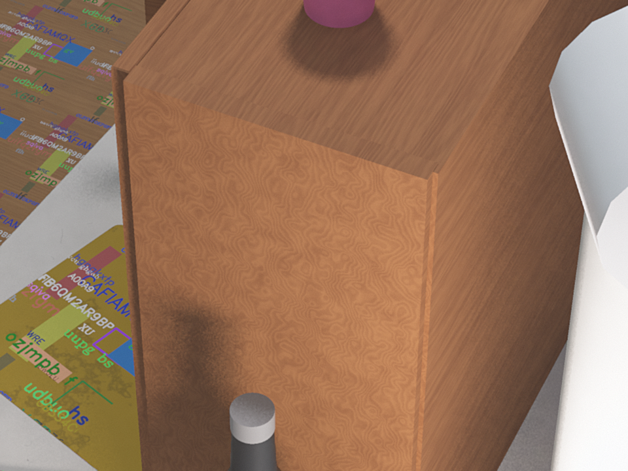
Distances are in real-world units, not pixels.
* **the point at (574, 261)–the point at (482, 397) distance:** 0.21 m.
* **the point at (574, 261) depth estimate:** 1.86 m.
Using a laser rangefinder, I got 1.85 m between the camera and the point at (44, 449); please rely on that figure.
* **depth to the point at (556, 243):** 1.77 m.
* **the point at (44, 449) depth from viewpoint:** 1.85 m.
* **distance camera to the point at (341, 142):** 1.4 m.
